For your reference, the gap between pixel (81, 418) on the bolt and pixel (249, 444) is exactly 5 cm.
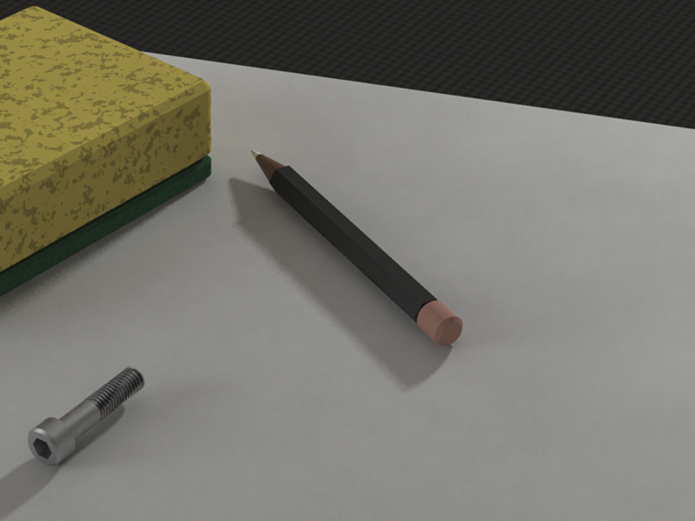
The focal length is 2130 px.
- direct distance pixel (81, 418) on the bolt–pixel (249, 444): 5 cm
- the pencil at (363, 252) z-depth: 70 cm
